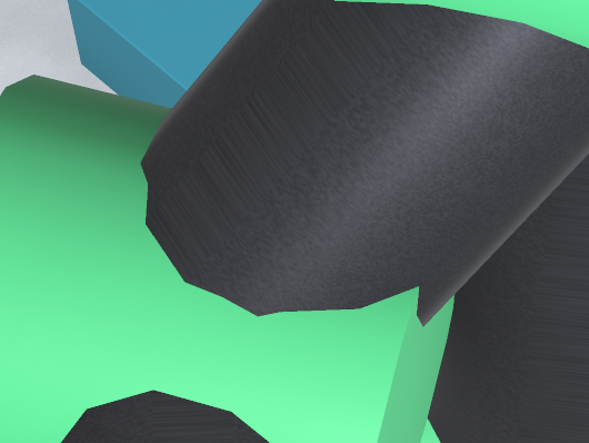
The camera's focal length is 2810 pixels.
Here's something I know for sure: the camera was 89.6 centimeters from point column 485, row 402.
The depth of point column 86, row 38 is 122.3 centimeters.
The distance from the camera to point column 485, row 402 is 89.6 centimeters.
